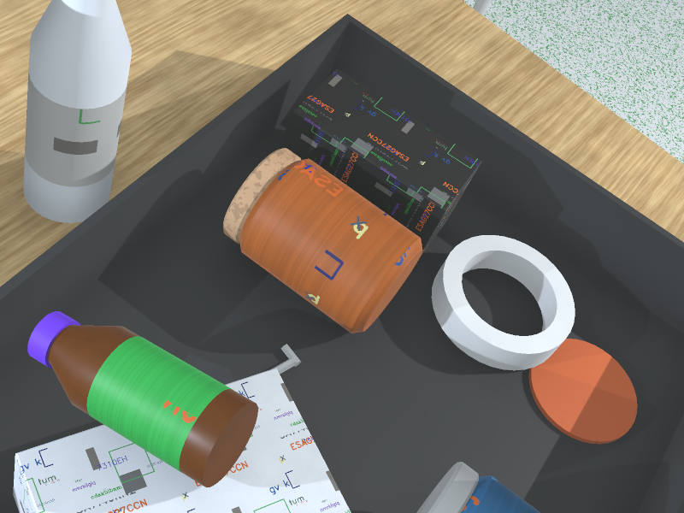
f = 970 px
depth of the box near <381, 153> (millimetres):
698
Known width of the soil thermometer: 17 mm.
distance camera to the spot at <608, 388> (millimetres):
723
